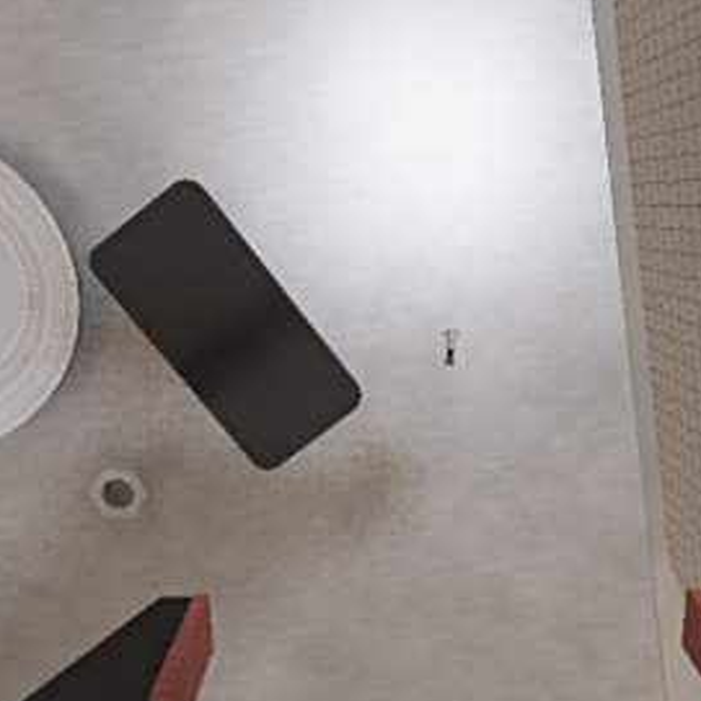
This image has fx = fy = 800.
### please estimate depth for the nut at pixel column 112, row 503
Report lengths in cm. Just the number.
41.5

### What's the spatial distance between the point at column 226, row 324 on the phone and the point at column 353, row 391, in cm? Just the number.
7.2

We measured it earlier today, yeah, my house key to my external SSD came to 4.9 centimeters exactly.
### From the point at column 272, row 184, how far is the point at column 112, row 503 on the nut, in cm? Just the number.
18.3

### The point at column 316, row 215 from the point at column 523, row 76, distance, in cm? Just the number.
12

